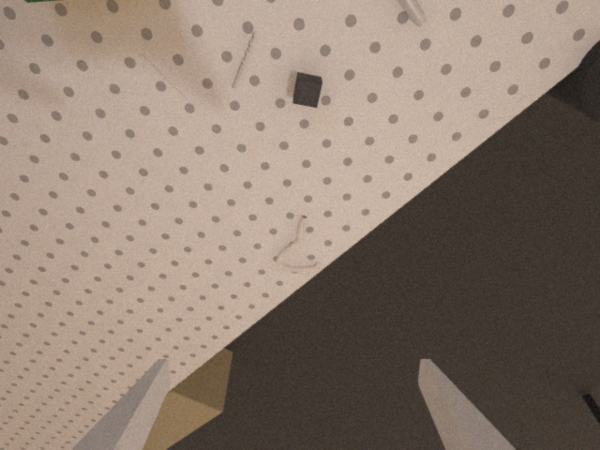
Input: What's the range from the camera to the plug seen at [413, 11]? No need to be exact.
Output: 31 centimetres
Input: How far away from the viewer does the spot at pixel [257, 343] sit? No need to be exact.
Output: 200 centimetres
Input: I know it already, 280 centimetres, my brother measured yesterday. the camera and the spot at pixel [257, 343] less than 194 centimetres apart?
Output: no
